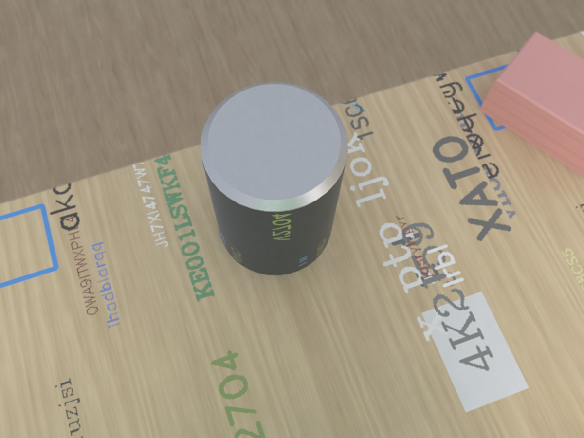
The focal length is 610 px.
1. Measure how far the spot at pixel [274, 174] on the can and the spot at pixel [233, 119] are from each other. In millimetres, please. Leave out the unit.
37
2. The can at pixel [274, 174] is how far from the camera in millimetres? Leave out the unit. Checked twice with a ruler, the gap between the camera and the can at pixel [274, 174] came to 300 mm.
300
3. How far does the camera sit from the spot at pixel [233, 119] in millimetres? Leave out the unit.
312
